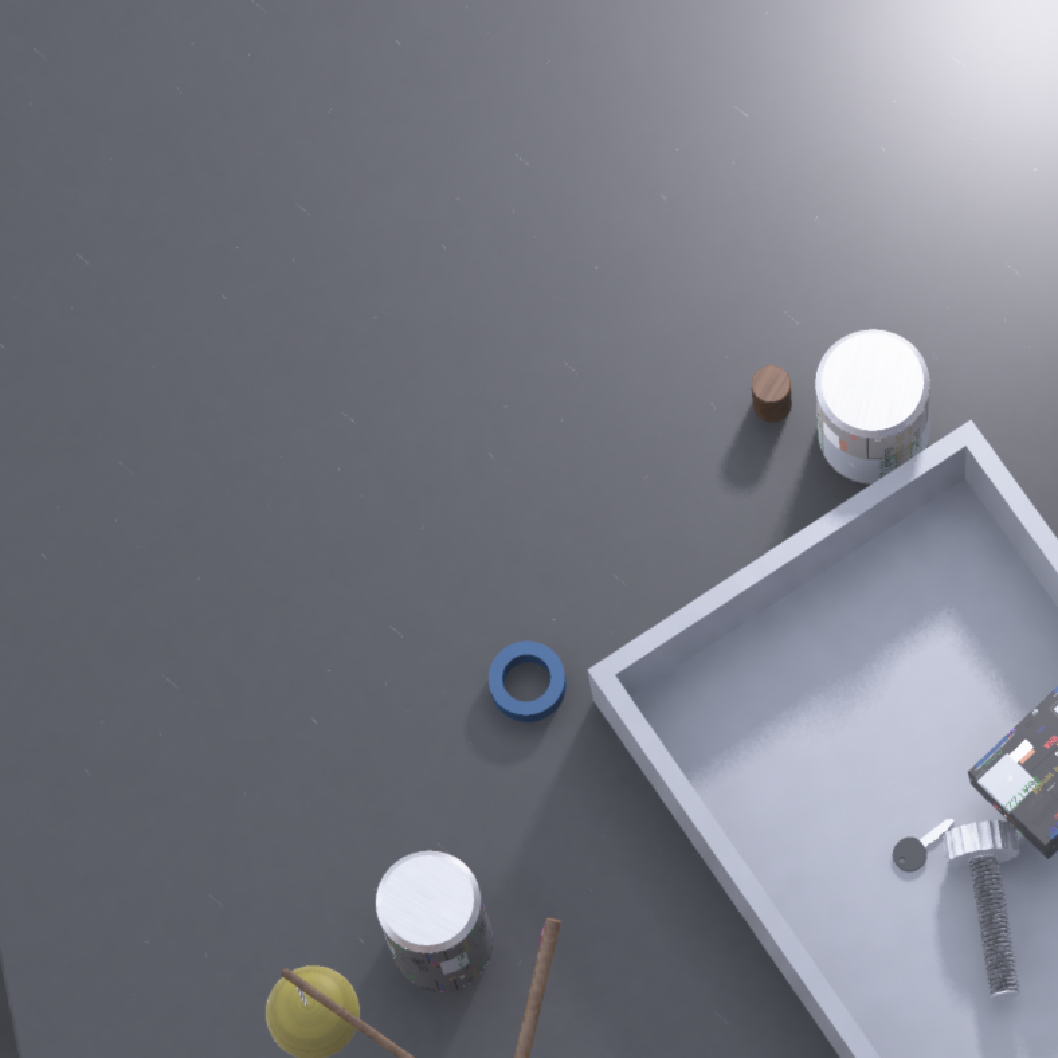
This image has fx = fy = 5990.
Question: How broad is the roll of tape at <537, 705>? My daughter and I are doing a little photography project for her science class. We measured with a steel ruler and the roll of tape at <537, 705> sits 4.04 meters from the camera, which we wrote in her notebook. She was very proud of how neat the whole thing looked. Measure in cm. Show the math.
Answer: Depth ≈ 404.0 cm (as stated)
Edge pixels: (489, 682), (565, 682)
Span in the image = 565 − 489 = 76 px
Physical span = depth × span in the image ÷ focal length = 404.0 × 76 ÷ 5990 = 5.1 cm
